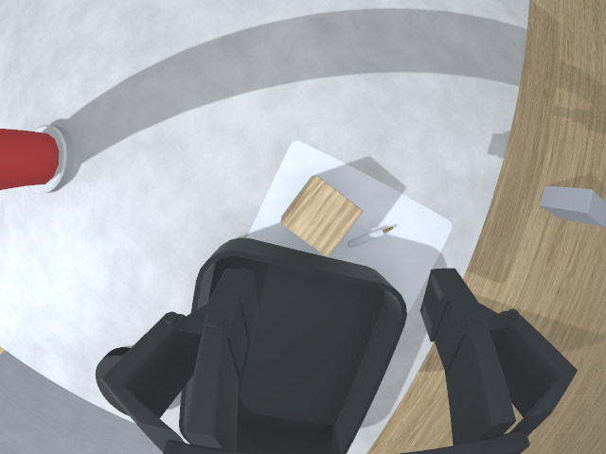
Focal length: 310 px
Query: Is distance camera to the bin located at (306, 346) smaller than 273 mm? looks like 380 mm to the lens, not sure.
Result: no
